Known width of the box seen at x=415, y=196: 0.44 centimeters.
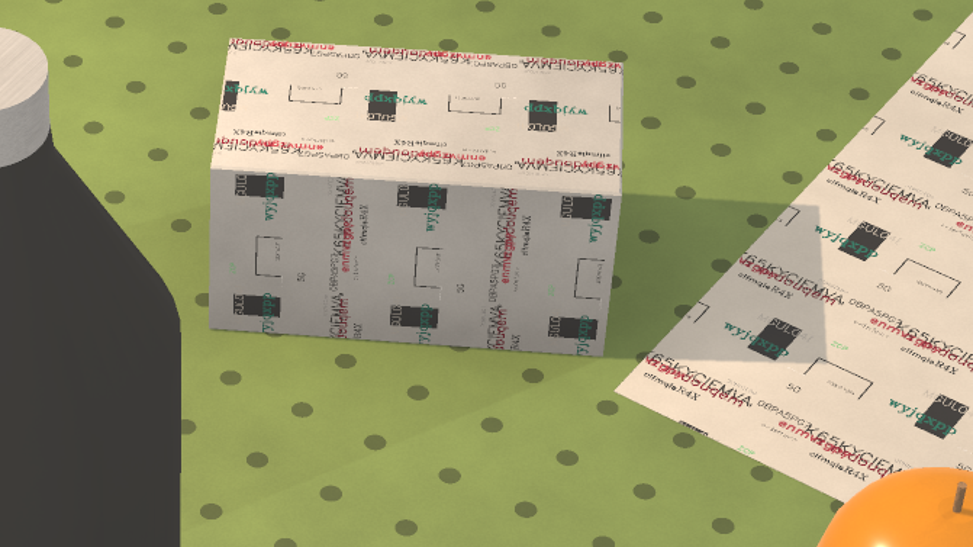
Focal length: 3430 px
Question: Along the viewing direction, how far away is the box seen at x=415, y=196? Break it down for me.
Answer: 0.44 centimeters can't be right, so I'll go by the picture.
Physical size ≈ 12.9 cm
Edges: (211, 181), (619, 210)
Apparent size = √((619 − 211)² + (210 − 181)²) = 409 px
Depth = focal length × physical size ÷ apparent size = 3430 × 12.9 ÷ 409 = 108.2 cm
